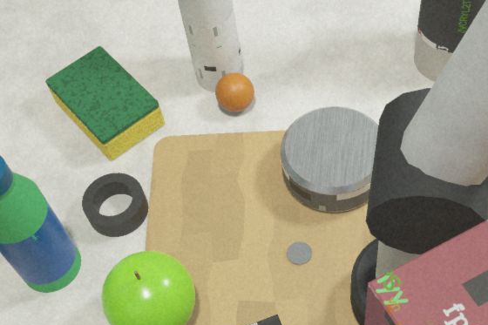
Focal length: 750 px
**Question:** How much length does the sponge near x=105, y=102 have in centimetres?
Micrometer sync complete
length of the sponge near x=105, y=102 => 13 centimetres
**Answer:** 13 centimetres end to end.

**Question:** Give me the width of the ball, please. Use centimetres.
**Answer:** 4.5 centimetres

